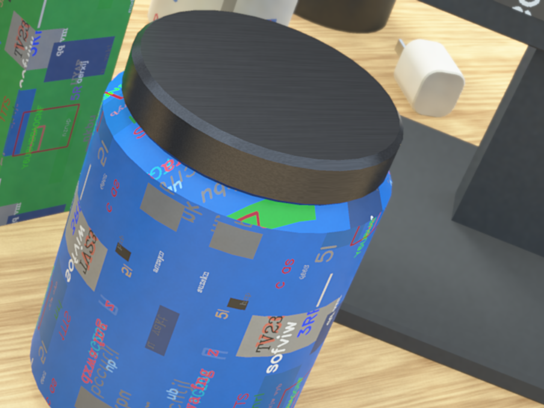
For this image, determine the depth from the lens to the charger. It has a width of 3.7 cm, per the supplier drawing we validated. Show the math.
Real size = 3.7 cm, as given
Opposite edges: (401, 89), (451, 59)
Apparent size = √((451 − 401)² + (89 − 59)²) = 58 px
Focal length ≈ 1340 px
Distance from the camera = focal length × real size / apparent size = 1340 × 3.7 / 58 = 85.5 cm
